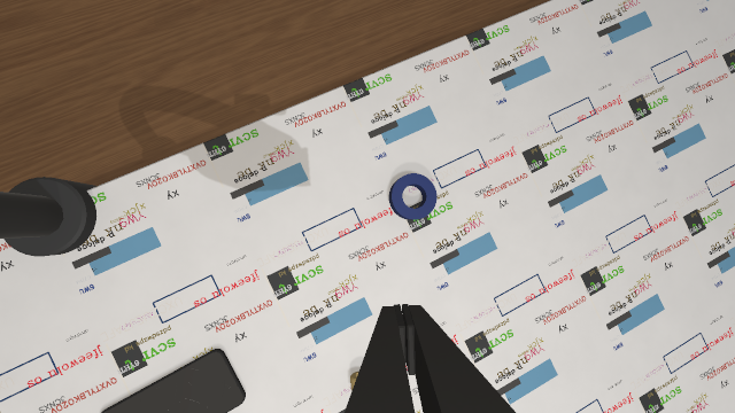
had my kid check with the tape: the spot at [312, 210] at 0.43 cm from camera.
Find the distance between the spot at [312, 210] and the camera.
0.43 cm can't be right. It looks like about 0.428 m.

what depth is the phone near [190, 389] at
0.388 m

